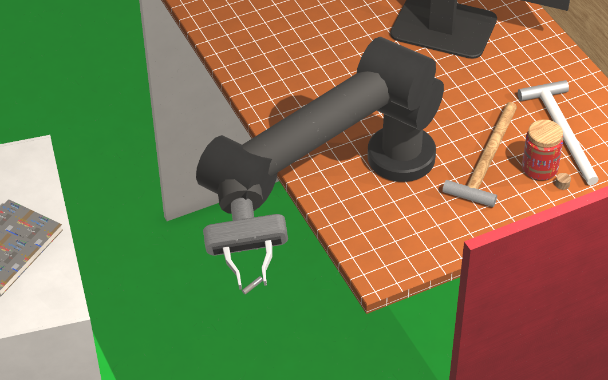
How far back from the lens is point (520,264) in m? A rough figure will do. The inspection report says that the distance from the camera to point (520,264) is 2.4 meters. 2.4
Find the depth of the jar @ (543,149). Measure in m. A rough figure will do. 3.1
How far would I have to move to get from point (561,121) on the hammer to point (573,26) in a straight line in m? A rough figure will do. 1
